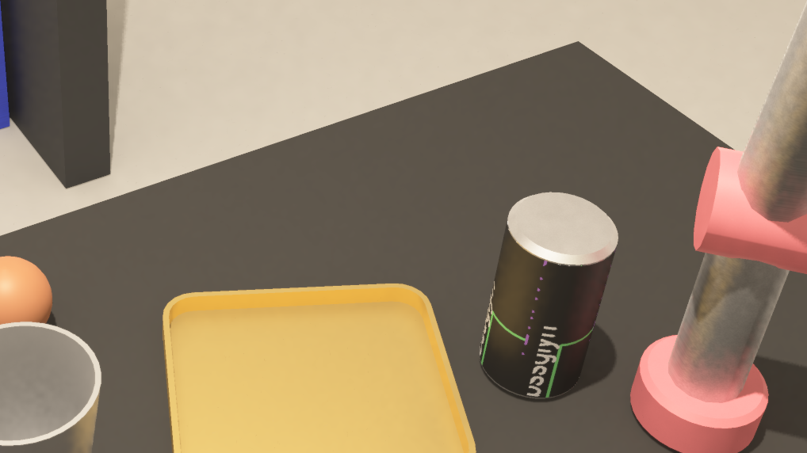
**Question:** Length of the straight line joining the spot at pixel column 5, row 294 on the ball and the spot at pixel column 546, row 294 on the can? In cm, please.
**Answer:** 32.9 cm

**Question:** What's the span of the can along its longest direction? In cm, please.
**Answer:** 13.3 cm

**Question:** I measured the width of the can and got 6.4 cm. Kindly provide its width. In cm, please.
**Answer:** 6.4 cm

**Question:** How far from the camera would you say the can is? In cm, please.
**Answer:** 77.7 cm

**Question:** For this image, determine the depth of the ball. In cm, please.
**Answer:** 81 cm

